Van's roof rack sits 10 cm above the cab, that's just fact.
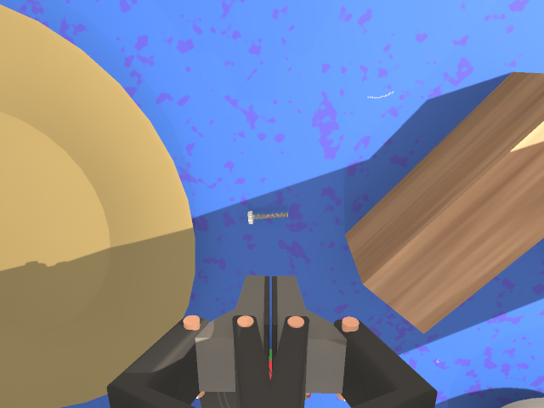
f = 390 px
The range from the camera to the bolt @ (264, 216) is 21.8 cm.
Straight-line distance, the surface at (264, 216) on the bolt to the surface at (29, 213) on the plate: 13.4 cm.
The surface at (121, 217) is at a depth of 21.6 cm.
